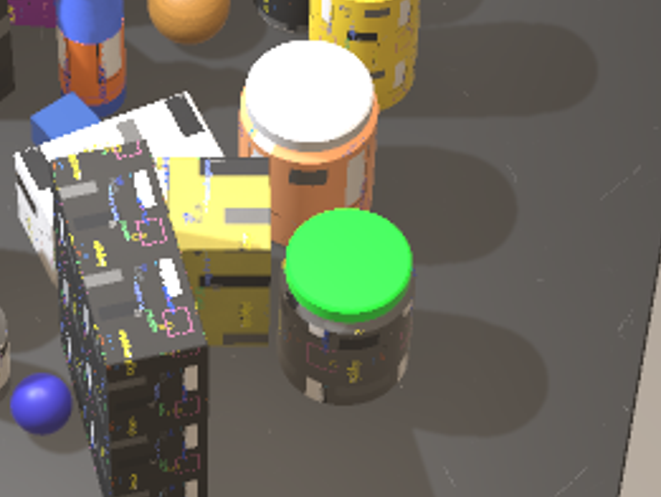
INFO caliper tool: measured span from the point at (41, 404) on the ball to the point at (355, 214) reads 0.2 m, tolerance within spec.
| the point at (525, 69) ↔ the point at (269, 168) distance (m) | 0.23 |
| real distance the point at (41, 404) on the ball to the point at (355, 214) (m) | 0.2 |
